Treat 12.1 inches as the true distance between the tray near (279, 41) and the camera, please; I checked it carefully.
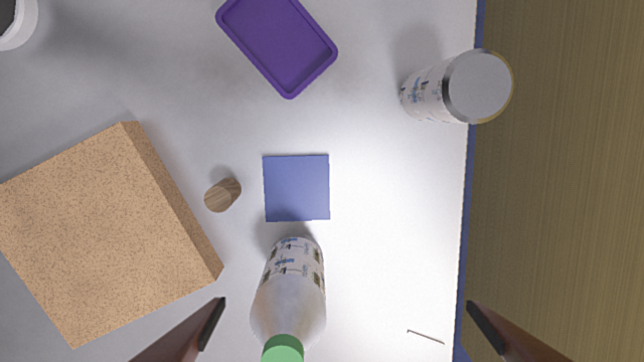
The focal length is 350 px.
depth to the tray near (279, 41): 12.1 inches
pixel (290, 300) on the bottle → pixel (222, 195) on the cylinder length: 4.4 inches
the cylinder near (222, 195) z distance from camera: 11.6 inches
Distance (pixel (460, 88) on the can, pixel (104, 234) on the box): 12.2 inches
